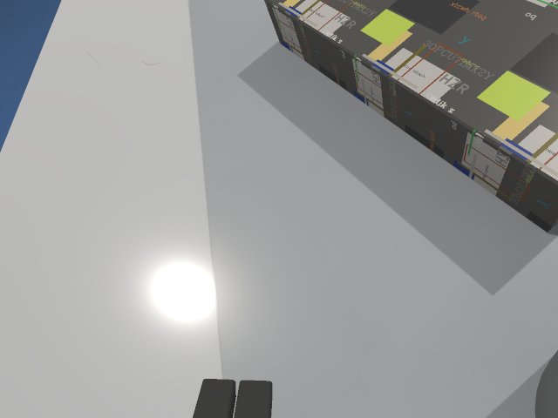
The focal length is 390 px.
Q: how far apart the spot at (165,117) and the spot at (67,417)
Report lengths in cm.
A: The vector from the spot at (165,117) to the spot at (67,417) has a length of 15.6 cm.
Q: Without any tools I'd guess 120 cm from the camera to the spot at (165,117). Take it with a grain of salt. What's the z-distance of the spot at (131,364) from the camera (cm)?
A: The scene depth at the spot at (131,364) is 16.7 cm.
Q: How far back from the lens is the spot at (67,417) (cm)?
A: Seen from the camera, the spot at (67,417) lies at a depth of 16.5 cm.
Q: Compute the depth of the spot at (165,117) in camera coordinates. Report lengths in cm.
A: The distance between the lens and the spot at (165,117) is 22.7 cm.
